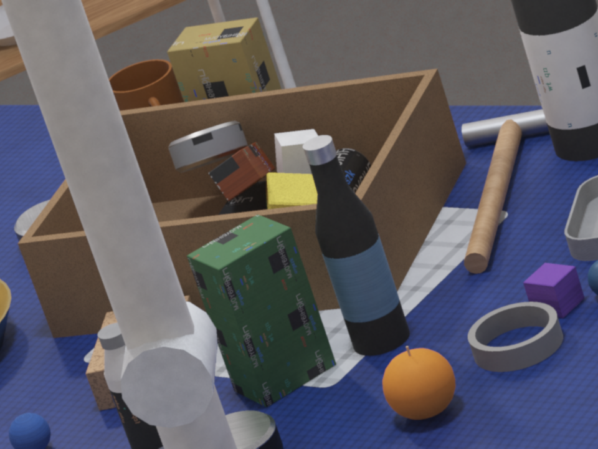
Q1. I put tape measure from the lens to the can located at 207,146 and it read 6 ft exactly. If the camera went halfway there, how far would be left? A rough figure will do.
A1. 3 ft

